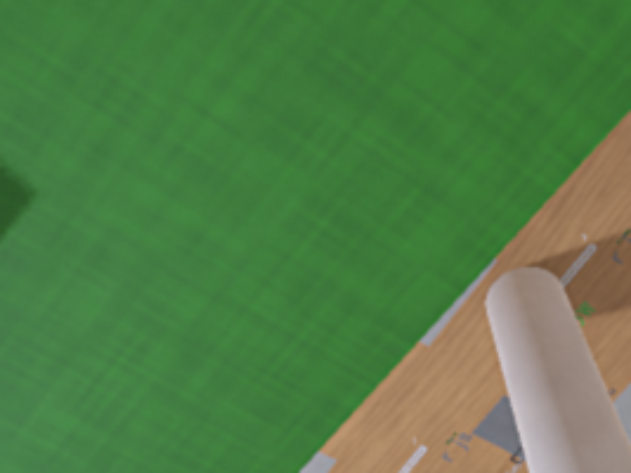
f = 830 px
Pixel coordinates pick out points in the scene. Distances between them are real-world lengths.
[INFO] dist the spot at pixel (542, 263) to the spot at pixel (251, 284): 76 centimetres.
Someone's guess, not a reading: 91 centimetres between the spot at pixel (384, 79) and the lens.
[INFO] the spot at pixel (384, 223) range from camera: 20 centimetres.
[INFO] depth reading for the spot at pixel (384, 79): 18 centimetres.
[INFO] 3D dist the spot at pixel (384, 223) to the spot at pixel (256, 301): 4 centimetres.
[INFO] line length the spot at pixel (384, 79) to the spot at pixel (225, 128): 4 centimetres.
